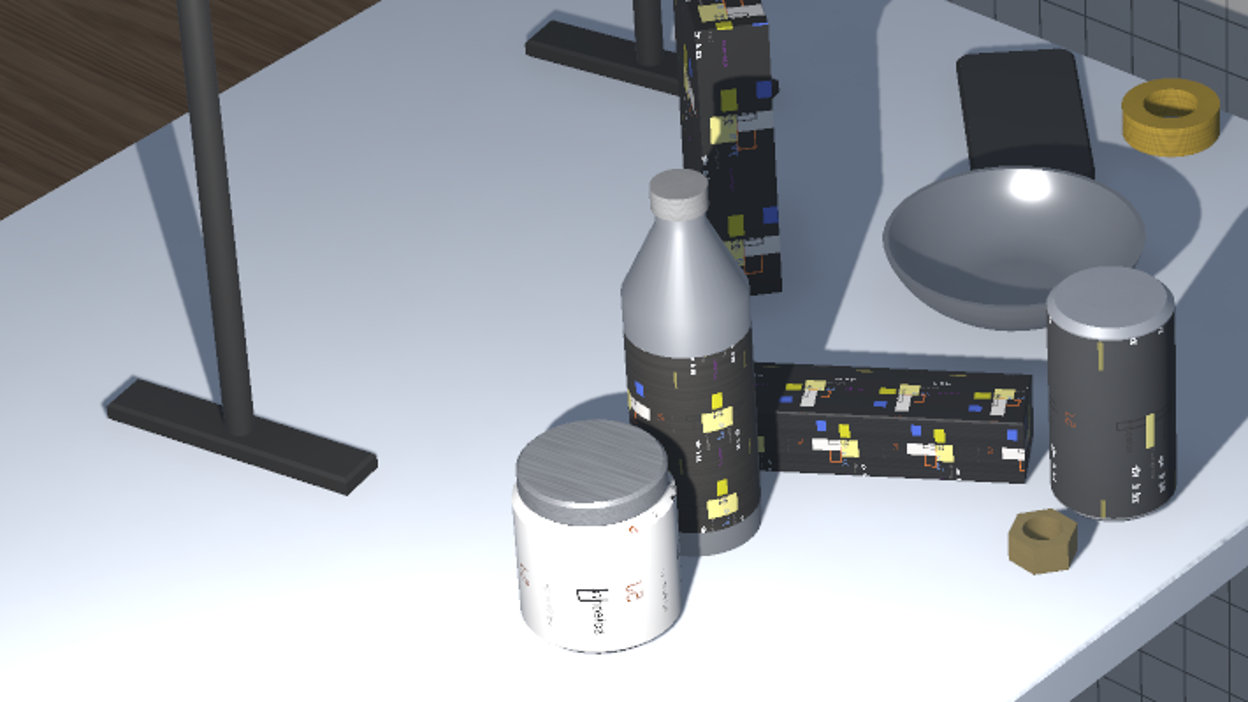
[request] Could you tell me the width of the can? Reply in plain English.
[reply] Maybe 0.2 feet.
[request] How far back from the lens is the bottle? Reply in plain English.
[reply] 9.4 feet, roughly.
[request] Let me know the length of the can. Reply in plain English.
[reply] Around 0.4 feet long.
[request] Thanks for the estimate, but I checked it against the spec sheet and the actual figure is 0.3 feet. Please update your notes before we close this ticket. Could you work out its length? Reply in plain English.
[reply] The answer is 0.3 feet.
